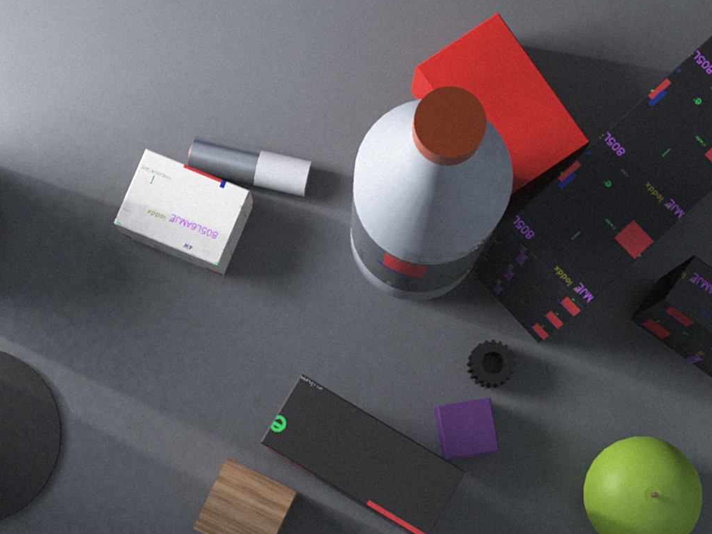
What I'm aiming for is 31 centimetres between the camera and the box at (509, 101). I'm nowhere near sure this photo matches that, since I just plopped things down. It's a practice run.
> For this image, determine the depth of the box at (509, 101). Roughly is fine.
The depth is 94 centimetres.
